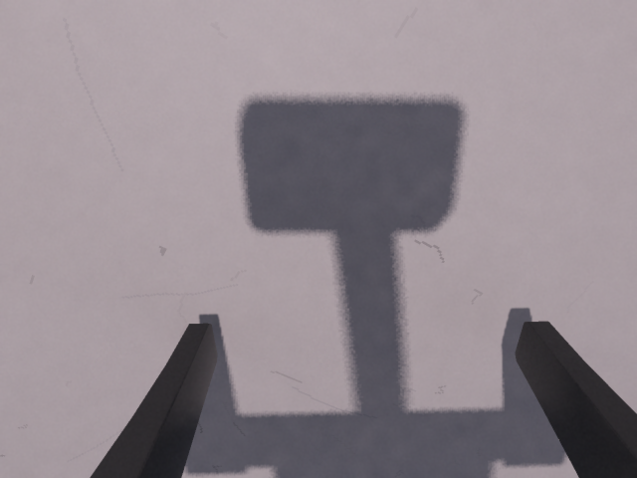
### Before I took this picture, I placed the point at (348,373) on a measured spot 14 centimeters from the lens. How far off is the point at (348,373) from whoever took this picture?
14 centimeters.

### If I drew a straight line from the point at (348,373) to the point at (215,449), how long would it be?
About 6.8 centimeters.

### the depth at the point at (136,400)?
About 14.4 centimeters.

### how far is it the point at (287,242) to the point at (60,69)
About 7.2 centimeters.

